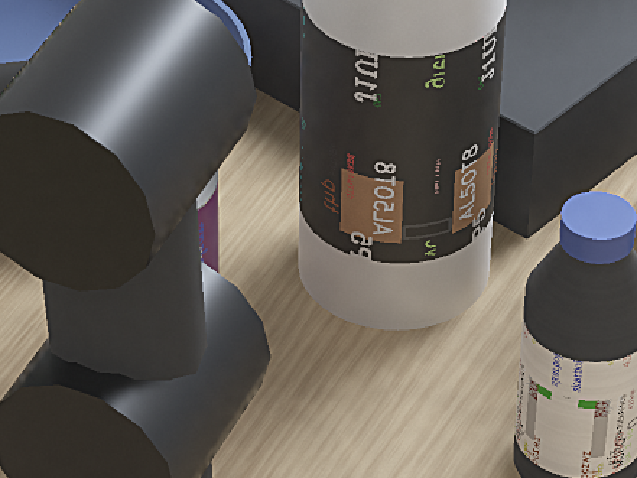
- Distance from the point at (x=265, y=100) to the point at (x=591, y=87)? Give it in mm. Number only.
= 178
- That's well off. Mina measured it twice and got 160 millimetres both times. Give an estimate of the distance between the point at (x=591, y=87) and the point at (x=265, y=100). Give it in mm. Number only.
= 160
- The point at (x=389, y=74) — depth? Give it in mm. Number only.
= 1199
